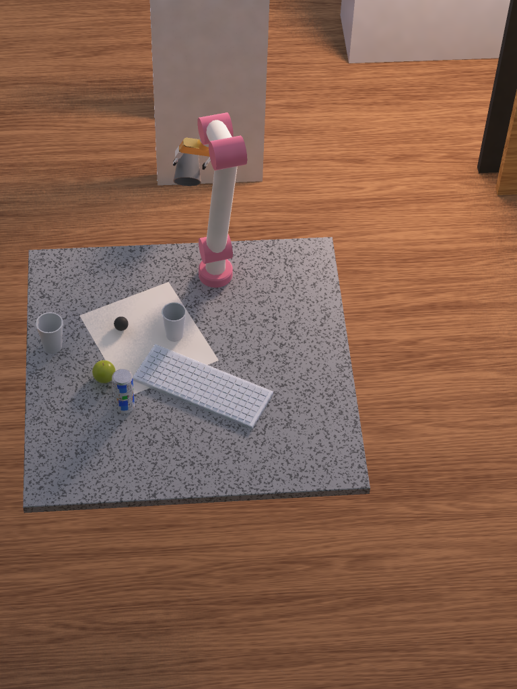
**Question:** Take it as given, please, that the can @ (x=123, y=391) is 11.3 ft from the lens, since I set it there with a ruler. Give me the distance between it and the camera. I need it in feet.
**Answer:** 11.3

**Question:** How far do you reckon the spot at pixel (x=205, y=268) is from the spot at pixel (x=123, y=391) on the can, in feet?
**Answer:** 1.6

